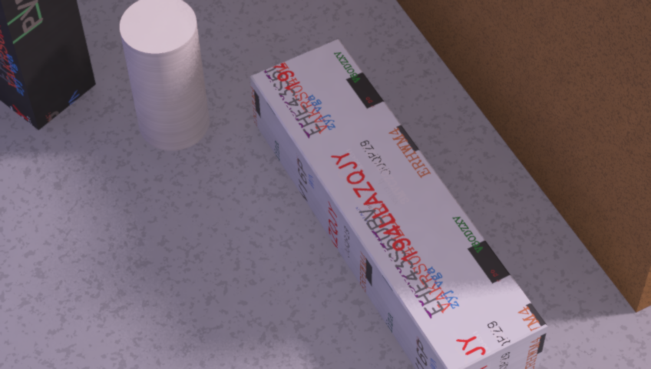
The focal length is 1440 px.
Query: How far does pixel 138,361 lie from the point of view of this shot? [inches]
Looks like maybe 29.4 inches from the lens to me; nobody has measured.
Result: Roughly 24.6 inches.
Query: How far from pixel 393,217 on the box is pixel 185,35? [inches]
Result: roughly 4.8 inches
